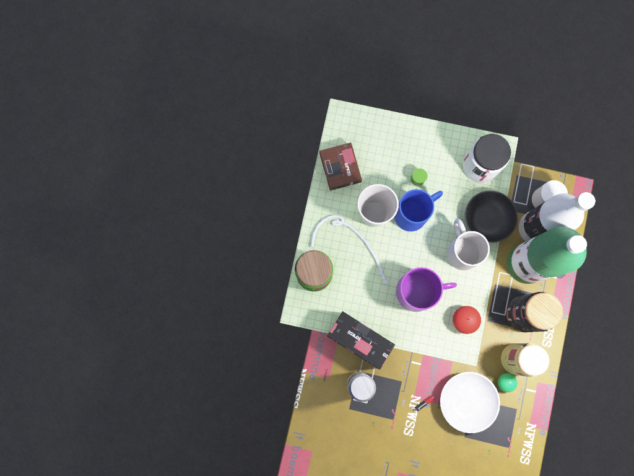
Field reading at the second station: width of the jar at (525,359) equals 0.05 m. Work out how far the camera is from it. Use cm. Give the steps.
Physical span = 5.0 cm (from the question)
Edges: (525, 343), (525, 375)
Span in the image = 375 - 343 = 32 px
Focal length ≈ 710 px
Depth = focal length × physical span / span in the image = 710 × 5.0 / 32 = 110.9 cm
